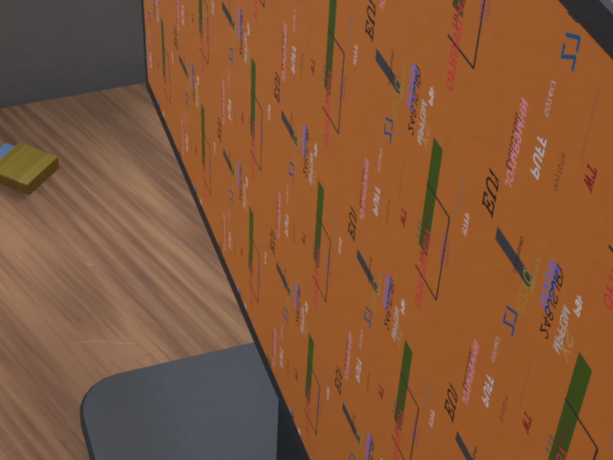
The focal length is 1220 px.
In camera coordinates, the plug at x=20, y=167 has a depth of 0.79 m.
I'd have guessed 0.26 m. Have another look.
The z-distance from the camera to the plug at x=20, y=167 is 0.79 m.
